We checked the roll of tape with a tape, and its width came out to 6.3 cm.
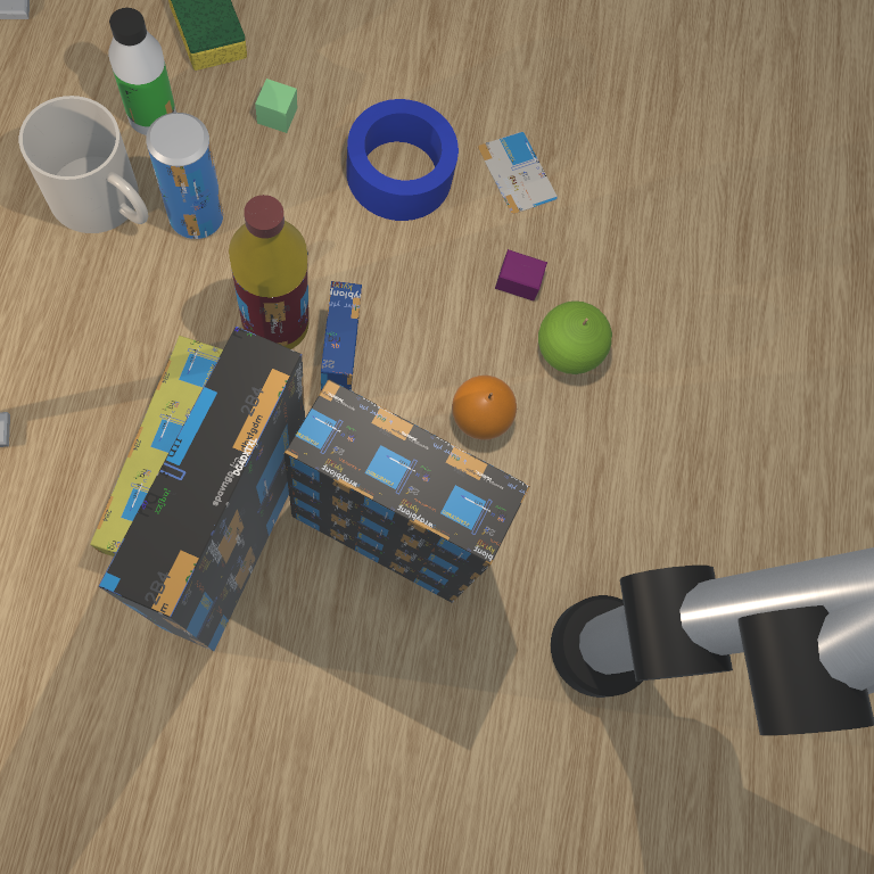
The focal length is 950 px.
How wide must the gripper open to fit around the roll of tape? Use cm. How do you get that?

Real size ≈ 6.3 cm, as given
No estimate is needed, so the answer is 6.3 cm.
